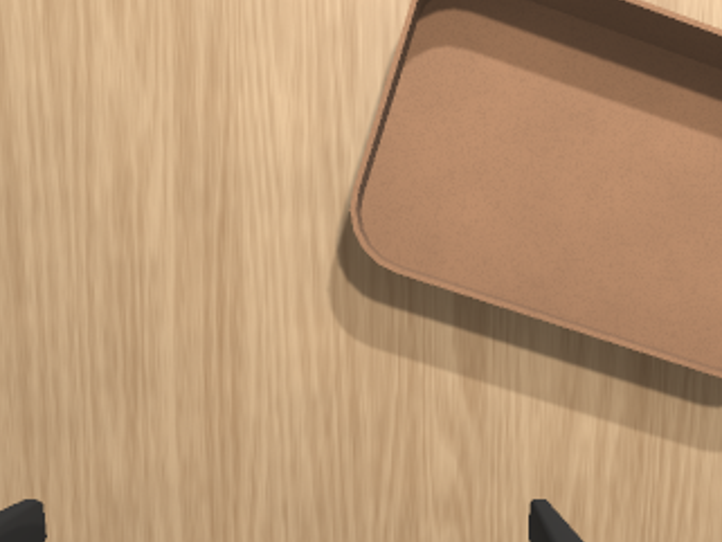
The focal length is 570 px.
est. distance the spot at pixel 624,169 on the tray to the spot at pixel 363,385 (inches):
7.4
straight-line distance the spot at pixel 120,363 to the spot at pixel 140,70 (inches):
6.2
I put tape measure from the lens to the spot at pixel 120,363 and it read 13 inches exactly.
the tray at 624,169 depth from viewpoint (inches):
11.7
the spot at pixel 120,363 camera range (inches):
13
